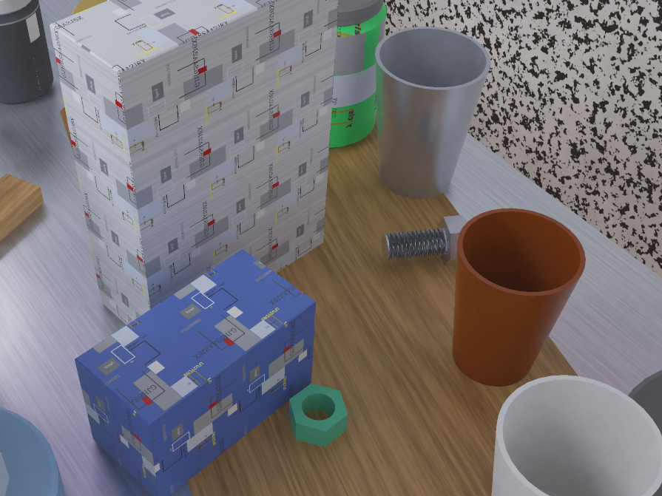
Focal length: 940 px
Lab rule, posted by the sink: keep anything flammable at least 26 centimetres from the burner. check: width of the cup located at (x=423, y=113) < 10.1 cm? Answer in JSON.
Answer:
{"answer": true}
